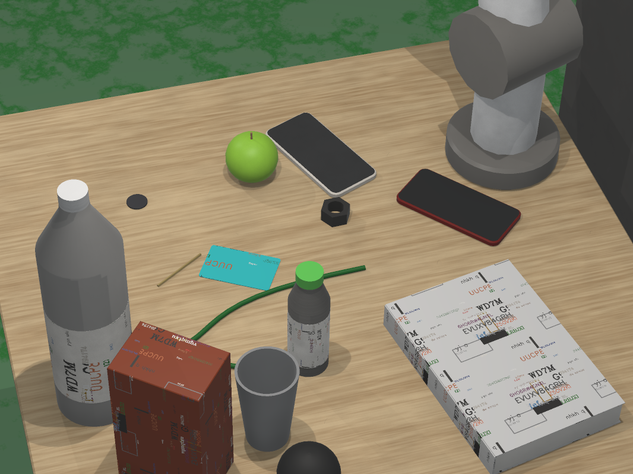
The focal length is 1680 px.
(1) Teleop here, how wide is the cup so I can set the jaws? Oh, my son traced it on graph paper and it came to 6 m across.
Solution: It looks closer to 6 centimetres, so I'd double-check that 6 m.
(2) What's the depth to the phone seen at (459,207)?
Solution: 205 centimetres.
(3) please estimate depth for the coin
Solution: 205 centimetres.
